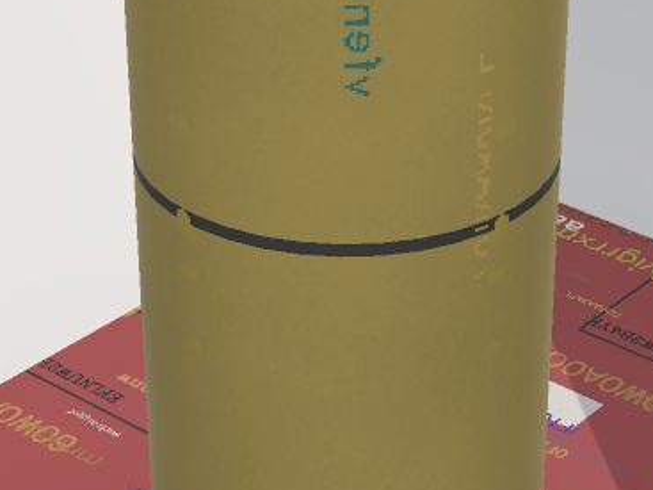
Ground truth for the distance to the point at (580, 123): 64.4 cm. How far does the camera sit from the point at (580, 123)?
64.4 cm

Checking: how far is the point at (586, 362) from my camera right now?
50.8 cm

